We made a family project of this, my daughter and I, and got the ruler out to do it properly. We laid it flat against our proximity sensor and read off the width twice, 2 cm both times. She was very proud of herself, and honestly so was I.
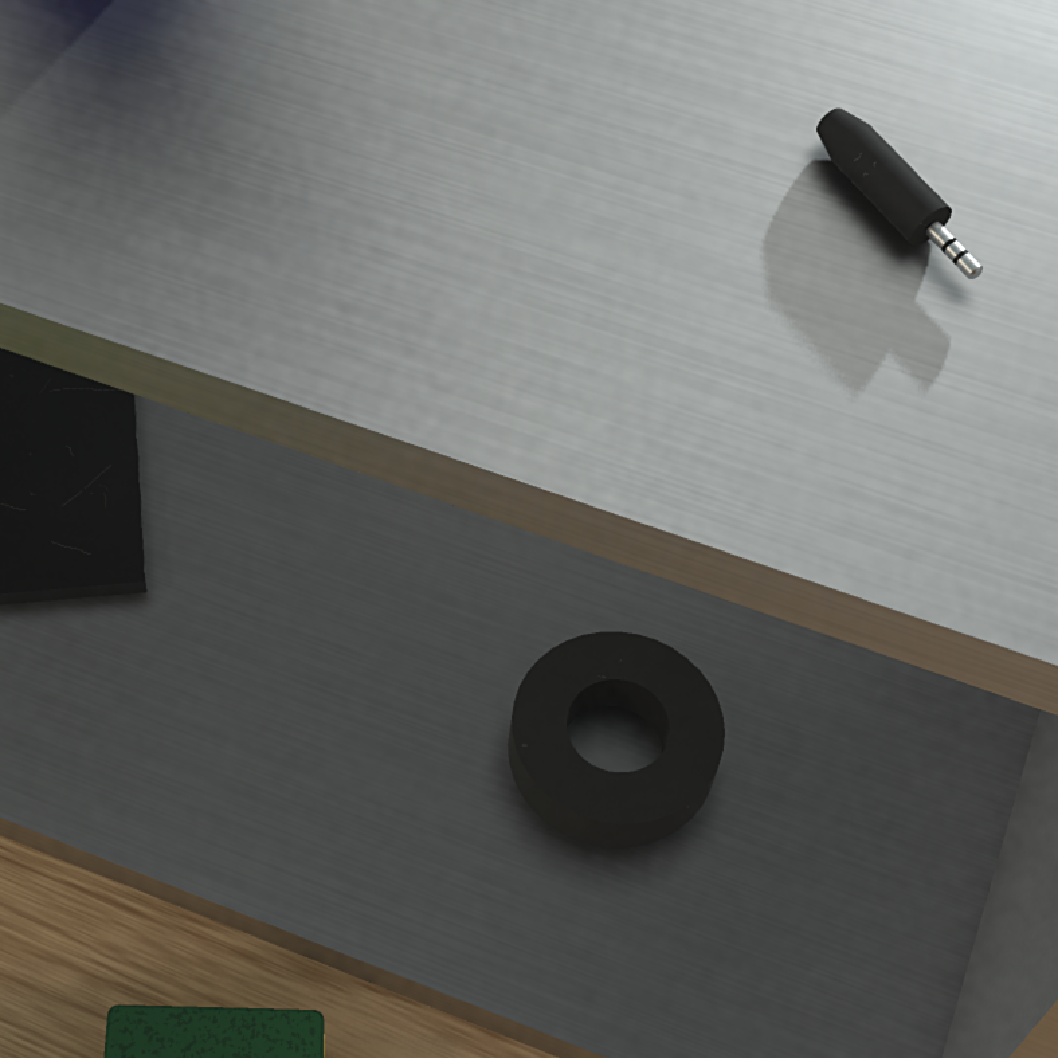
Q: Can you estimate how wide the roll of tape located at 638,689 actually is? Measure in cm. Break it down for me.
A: Depth ≈ 70.1 cm
Endpoints: (513, 705), (715, 773)
Size in pixels = √((715 - 513)² + (773 - 705)²) = 213 px
Focal length ≈ 2260 px
Actual size = depth · size in pixels / focal length = 70.1 · 213 / 2260 = 6.6 cm
